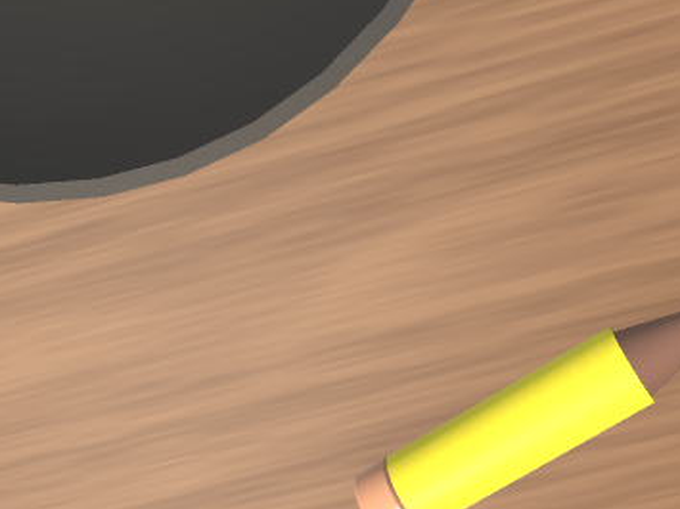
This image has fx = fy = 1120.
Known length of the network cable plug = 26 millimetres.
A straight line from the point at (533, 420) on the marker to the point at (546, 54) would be 69 millimetres long.
